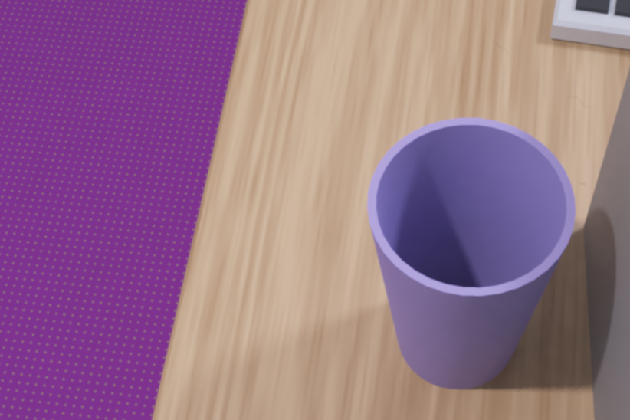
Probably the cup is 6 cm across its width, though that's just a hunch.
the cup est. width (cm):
7
